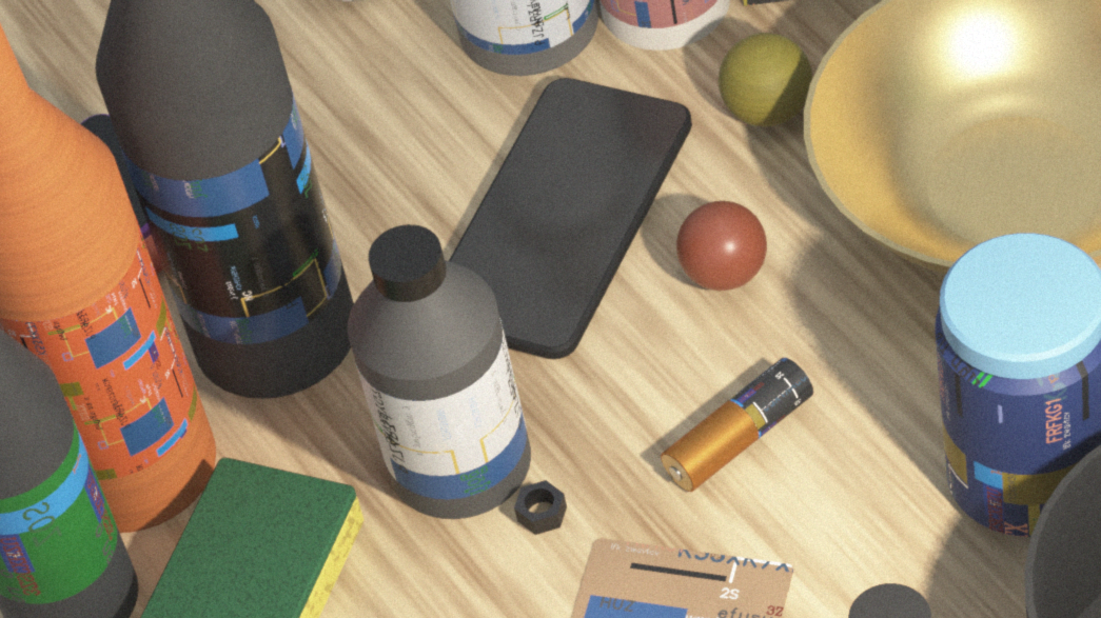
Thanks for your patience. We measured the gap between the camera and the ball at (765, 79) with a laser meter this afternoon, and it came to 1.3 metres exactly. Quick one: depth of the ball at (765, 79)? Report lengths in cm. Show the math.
Distance ≈ 130.0 cm (given)
No estimate is needed, so the answer is 130.0 cm.
